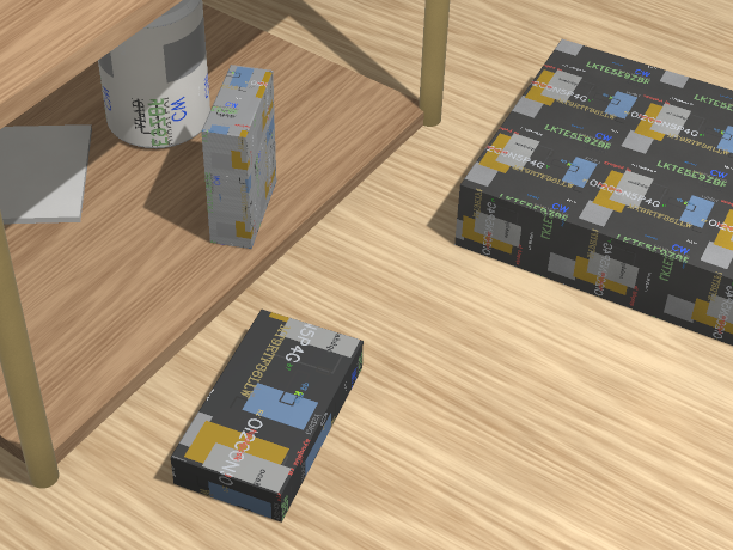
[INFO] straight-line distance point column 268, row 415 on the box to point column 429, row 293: 16 cm
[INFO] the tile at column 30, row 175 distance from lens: 95 cm
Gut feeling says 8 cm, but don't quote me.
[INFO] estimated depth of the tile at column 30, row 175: 95 cm
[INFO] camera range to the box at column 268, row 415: 80 cm
